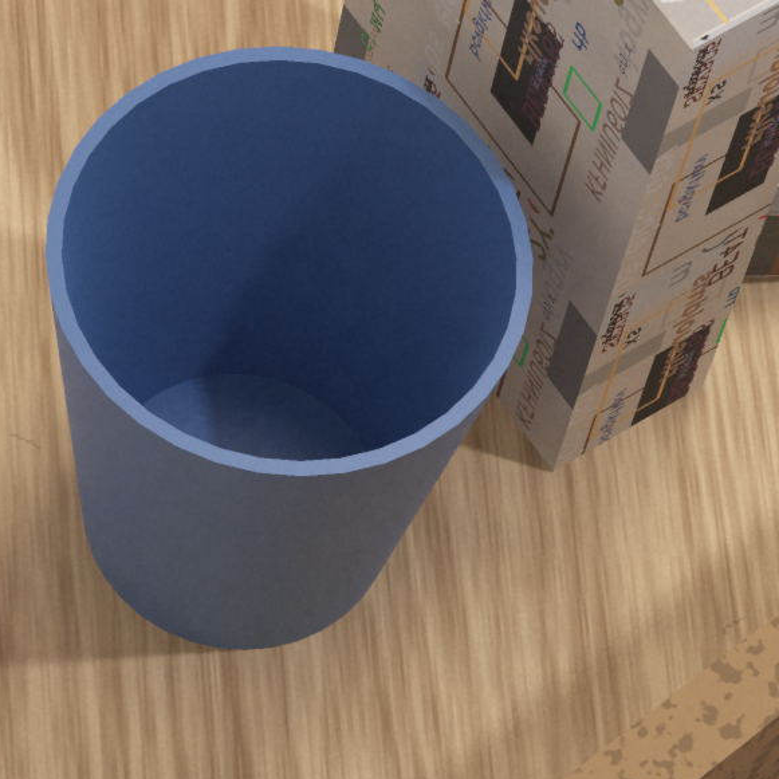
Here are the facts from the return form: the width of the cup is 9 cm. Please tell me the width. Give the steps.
True span ~ 9.0 cm (as stated)
So the width is 9.0 cm.
